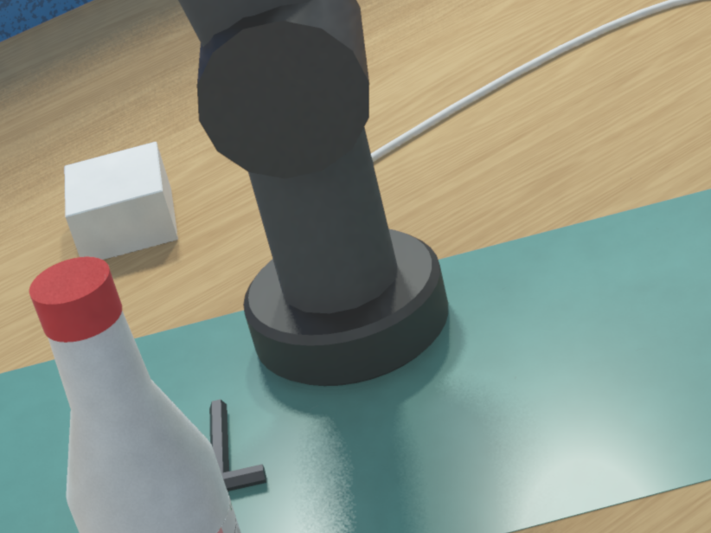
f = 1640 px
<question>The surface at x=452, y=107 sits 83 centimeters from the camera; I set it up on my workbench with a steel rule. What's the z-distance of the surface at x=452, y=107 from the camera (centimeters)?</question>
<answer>83</answer>
